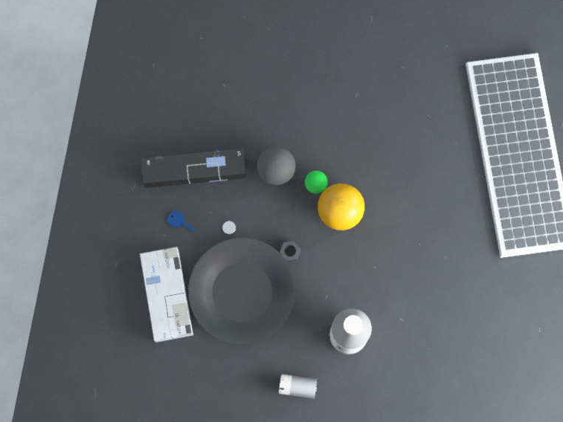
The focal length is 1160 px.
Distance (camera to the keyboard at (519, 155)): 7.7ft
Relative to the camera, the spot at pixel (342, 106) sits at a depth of 7.8ft.
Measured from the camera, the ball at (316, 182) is 7.6ft away.
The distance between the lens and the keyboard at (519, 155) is 7.7ft.
